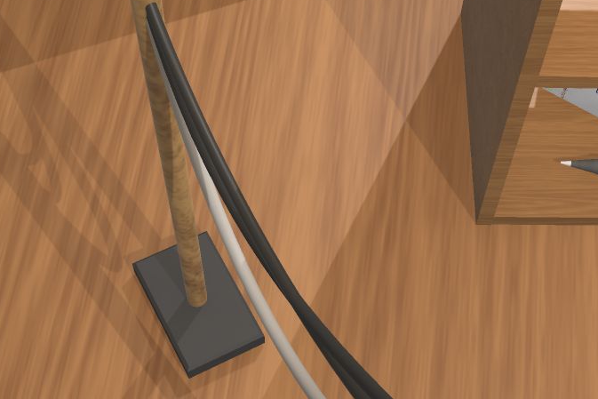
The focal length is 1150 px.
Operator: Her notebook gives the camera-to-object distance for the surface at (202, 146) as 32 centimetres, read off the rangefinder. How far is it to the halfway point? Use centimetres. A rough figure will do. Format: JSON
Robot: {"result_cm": 16}
